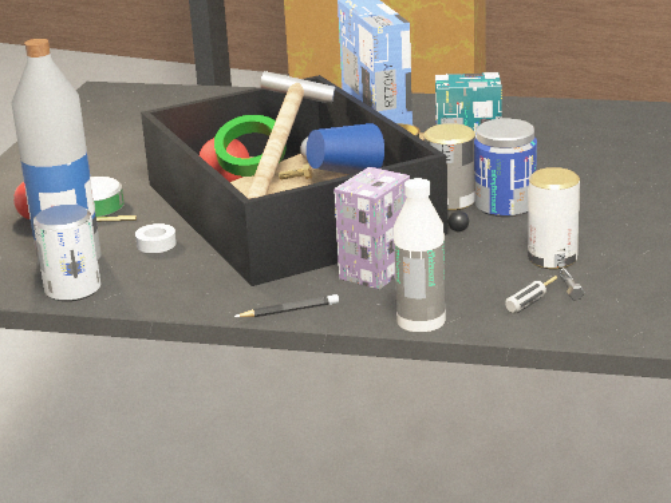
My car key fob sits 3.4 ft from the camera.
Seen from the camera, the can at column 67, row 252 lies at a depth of 6 ft.
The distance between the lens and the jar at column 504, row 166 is 6.6 ft.
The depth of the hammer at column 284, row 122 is 6.8 ft.
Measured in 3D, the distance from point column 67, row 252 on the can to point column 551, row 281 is 2 ft.
